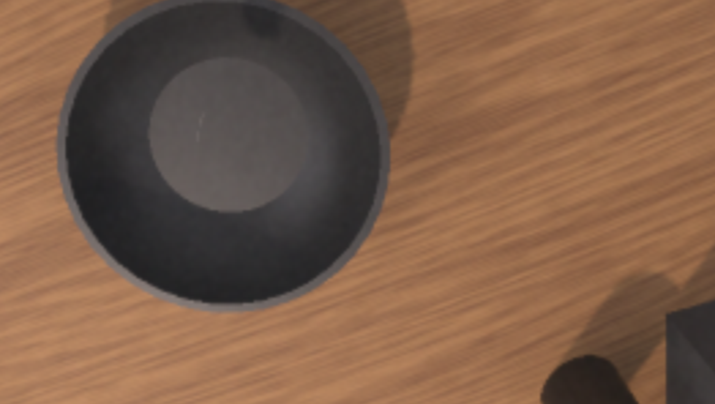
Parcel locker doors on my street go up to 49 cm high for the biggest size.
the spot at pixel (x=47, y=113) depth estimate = 27 cm.
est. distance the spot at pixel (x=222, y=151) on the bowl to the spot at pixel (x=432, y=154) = 7 cm.
